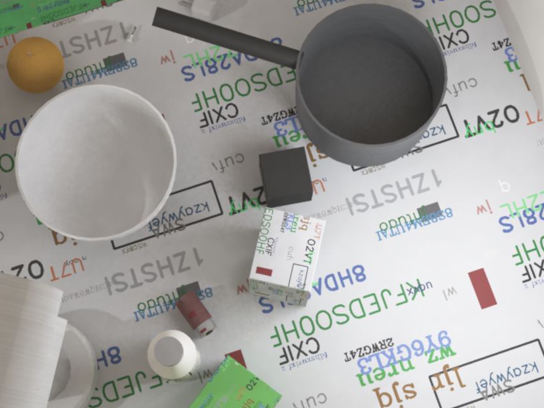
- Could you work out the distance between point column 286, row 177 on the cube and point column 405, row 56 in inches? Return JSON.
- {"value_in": 8.9}
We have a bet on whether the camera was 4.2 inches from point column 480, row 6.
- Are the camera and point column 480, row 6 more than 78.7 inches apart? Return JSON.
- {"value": false}
